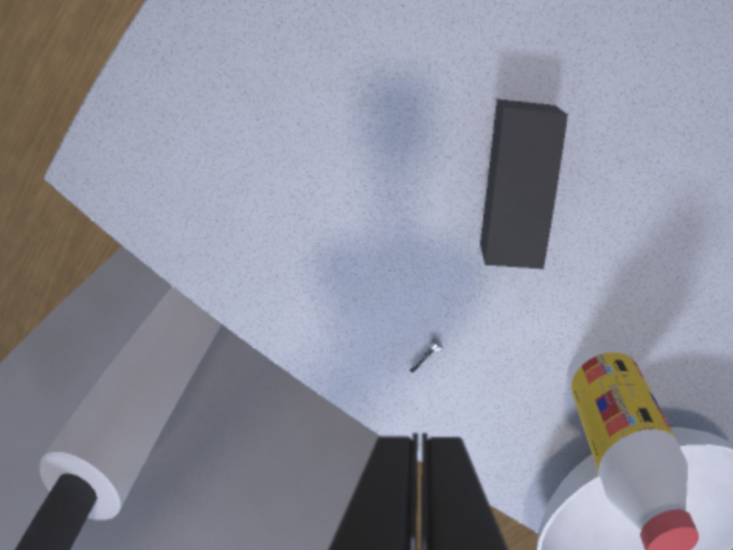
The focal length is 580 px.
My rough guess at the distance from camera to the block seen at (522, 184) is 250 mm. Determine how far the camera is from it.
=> 313 mm.
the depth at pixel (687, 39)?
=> 294 mm.
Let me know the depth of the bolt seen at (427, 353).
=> 397 mm.
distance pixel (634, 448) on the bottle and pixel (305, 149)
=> 262 mm.
